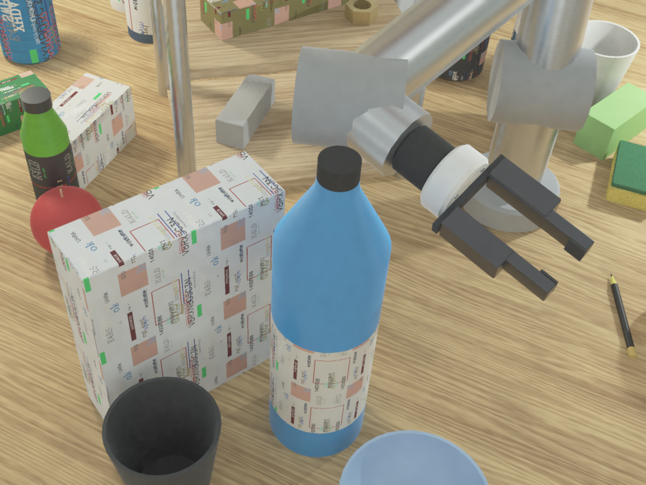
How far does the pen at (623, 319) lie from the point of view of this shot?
Roughly 87.8 cm.

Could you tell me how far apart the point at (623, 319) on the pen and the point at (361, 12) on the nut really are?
Roughly 43.3 cm.

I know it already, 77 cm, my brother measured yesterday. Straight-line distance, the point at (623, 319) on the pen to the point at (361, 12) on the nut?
77 cm.

